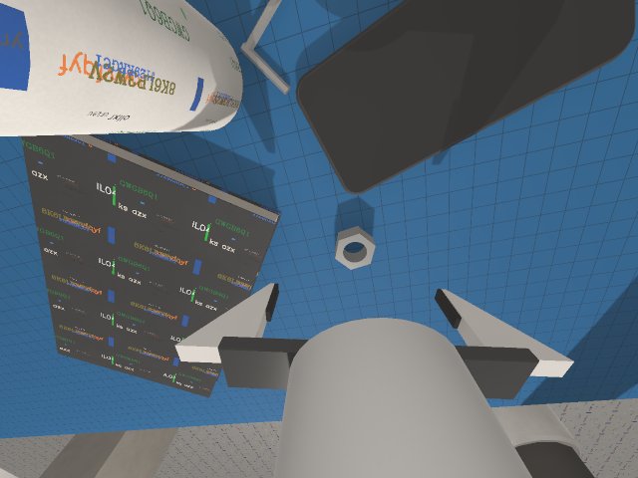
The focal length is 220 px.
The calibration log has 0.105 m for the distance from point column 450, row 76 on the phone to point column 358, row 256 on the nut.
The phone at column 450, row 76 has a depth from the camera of 0.104 m.
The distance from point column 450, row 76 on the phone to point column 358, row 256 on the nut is 0.105 m.
